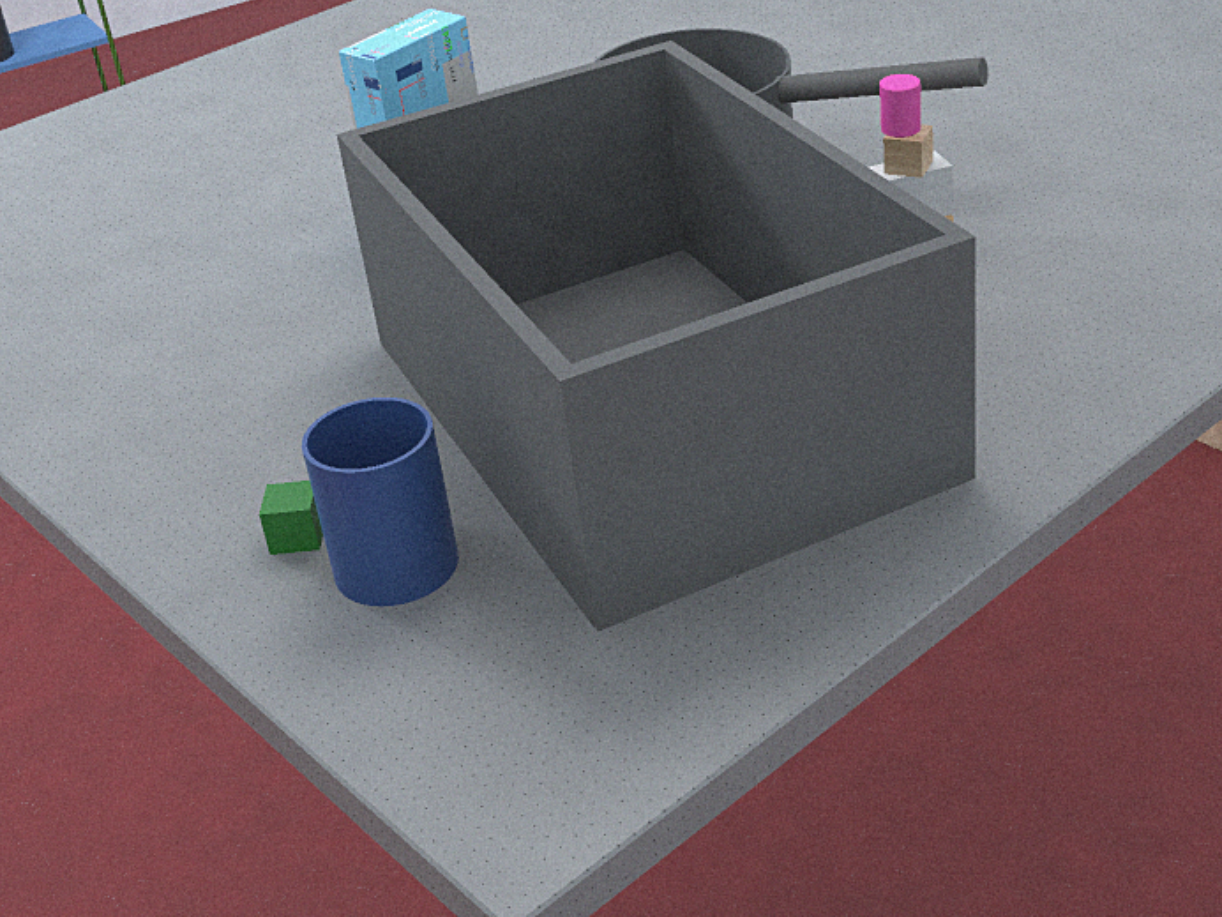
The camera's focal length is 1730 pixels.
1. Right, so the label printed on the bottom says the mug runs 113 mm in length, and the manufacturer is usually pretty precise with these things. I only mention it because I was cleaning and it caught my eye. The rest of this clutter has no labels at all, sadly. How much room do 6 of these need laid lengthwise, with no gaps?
678 mm.
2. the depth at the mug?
902 mm.
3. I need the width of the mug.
67 mm.
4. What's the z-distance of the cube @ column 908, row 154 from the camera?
1169 mm.
